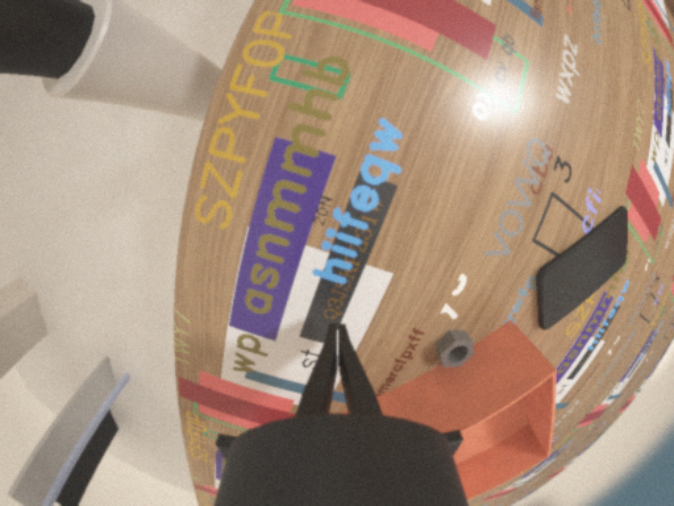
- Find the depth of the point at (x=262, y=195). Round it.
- around 14 cm
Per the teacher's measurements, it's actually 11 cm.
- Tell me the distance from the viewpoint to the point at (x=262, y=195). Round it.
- 11 cm
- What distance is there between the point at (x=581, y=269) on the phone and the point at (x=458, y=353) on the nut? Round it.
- around 10 cm
